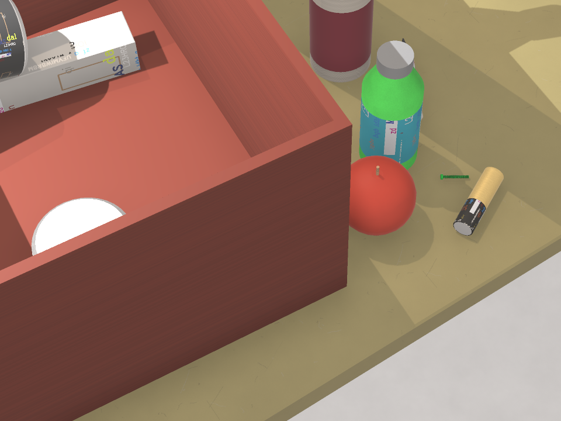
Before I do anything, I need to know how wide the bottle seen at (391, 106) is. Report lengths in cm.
Approx. 5.1cm
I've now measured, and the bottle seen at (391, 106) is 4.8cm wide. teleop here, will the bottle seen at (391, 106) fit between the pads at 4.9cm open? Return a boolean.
True
